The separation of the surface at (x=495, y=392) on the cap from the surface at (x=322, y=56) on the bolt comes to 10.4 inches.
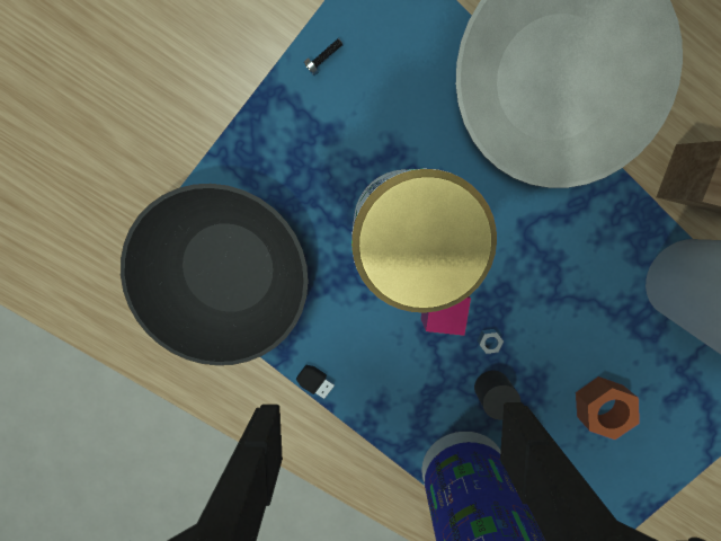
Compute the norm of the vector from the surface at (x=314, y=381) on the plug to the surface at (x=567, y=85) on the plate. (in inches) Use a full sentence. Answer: From the surface at (x=314, y=381) on the plug to the surface at (x=567, y=85) on the plate it is 10.9 inches.
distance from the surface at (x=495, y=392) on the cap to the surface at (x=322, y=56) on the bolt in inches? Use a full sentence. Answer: Taking depth into account, the surface at (x=495, y=392) on the cap and the surface at (x=322, y=56) on the bolt are 10.4 inches apart.
